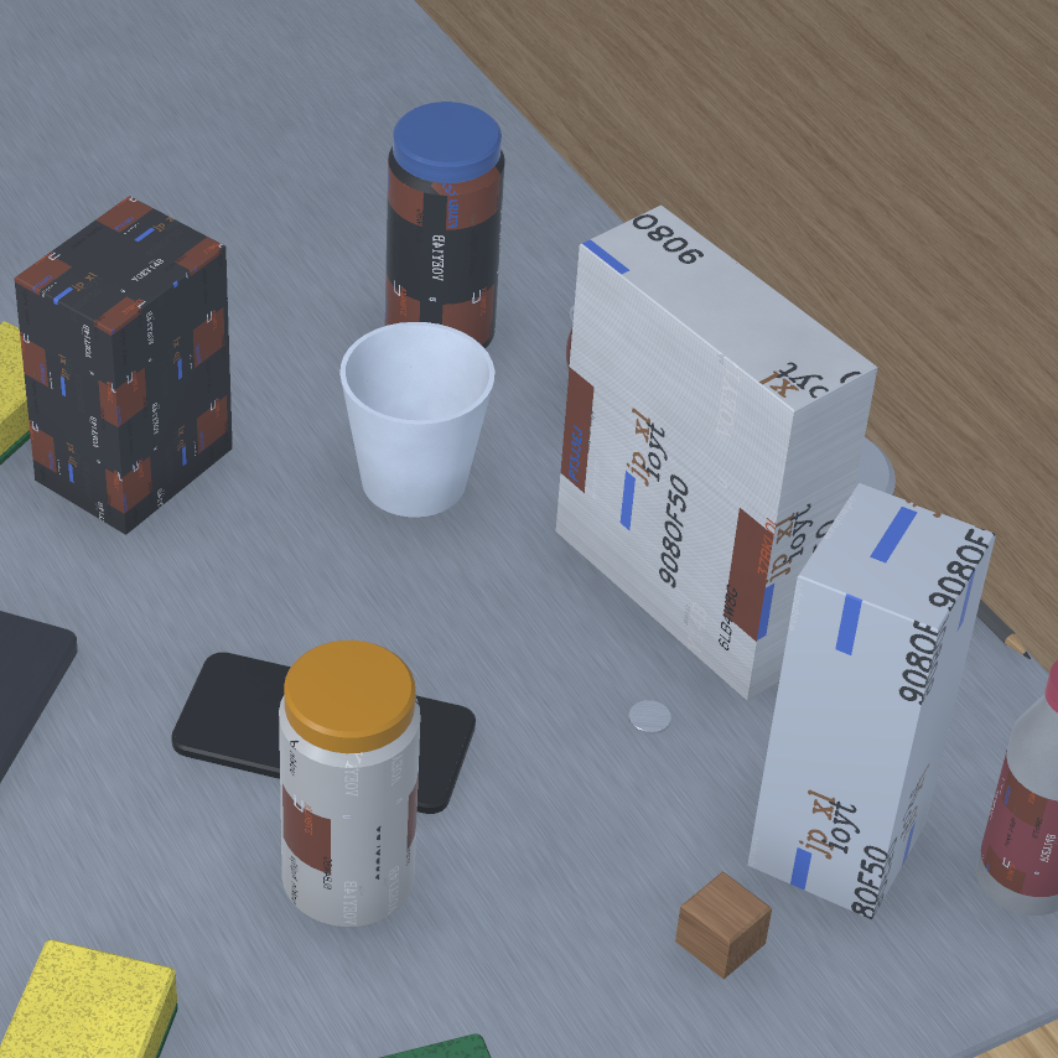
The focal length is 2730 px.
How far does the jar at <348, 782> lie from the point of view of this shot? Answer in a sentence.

The depth is 4.2 feet.

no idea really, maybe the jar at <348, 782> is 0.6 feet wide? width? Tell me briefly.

Maybe 0.2 feet.

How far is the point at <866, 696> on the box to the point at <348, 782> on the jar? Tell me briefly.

~0.8 feet

